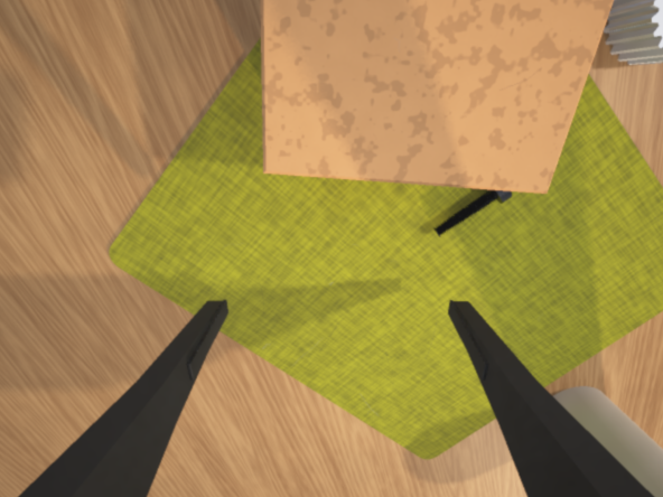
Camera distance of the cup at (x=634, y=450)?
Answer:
17.3 cm
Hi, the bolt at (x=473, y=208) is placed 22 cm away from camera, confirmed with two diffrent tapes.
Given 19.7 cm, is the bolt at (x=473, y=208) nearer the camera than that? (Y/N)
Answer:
N
